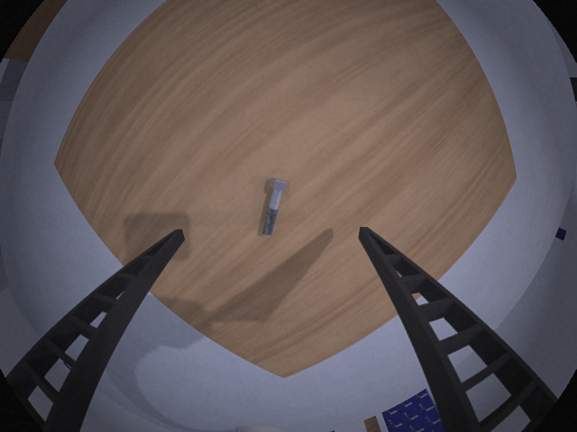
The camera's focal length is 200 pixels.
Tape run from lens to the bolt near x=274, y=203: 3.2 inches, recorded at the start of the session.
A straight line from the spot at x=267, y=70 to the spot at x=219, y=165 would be 1.8 inches long.
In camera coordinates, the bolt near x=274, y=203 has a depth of 3.2 inches.
